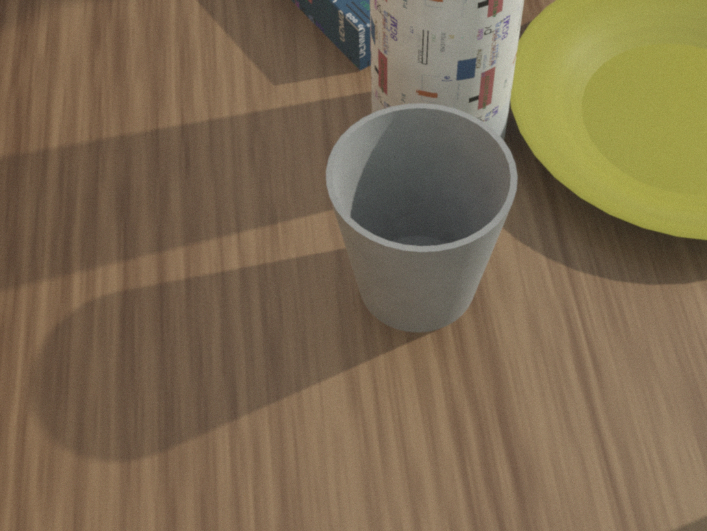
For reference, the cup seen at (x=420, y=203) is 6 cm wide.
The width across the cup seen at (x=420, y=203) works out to 6 cm.
